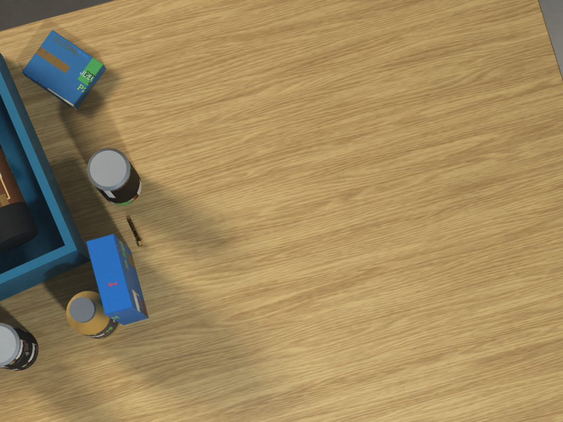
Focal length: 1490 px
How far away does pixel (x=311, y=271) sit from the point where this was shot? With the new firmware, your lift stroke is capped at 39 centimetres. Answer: 192 centimetres
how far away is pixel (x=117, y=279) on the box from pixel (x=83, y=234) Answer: 21 centimetres
